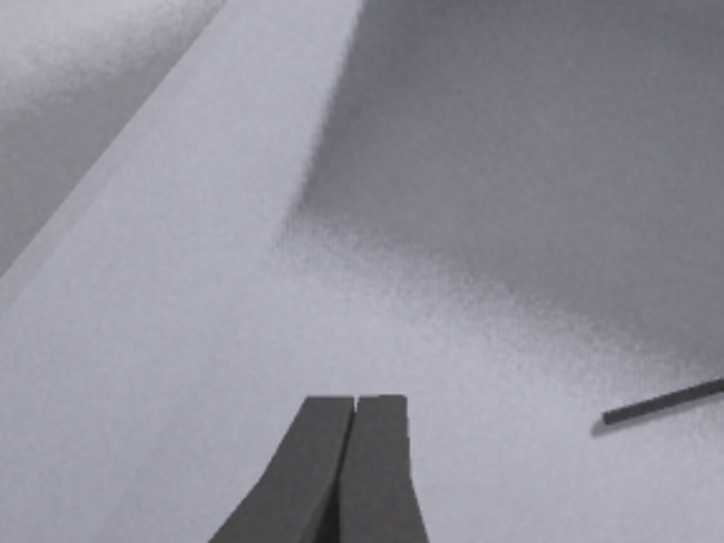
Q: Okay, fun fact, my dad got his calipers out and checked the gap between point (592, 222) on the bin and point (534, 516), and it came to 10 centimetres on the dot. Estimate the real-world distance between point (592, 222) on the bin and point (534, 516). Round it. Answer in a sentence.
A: I get 10 centimetres.
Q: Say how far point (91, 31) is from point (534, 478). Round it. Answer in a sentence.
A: I get 27 centimetres.
